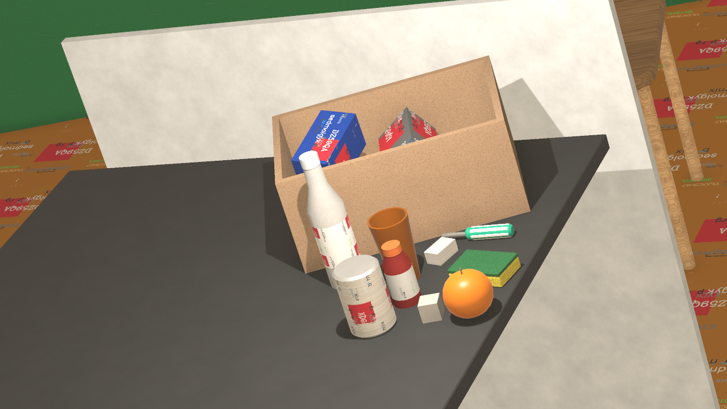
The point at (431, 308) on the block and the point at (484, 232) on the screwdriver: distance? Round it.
About 0.2 m apart.
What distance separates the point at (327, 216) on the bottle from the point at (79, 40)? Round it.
It comes to 1 m.
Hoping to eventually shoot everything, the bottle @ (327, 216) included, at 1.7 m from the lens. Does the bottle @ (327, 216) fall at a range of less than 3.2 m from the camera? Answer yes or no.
no
